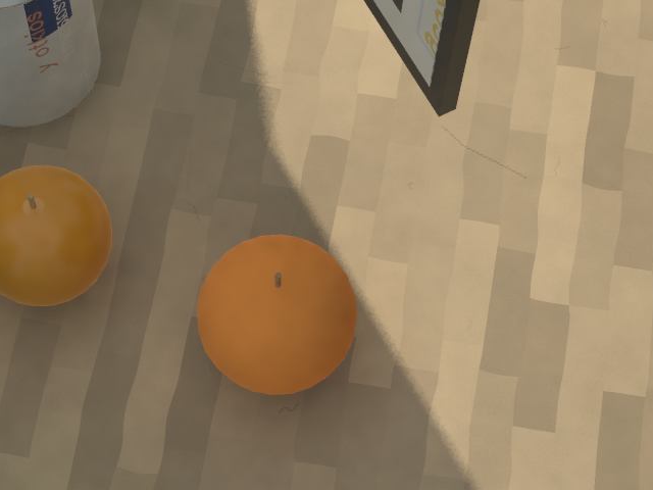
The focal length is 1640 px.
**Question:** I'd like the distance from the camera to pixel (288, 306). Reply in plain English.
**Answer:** Its depth is about 680mm.

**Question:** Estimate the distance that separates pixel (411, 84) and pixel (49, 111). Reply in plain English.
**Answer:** I get 176mm.

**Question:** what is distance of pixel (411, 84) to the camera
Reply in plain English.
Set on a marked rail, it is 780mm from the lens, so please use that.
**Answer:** It's 780mm away.

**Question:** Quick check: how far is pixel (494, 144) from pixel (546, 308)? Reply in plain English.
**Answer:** I get 86mm.

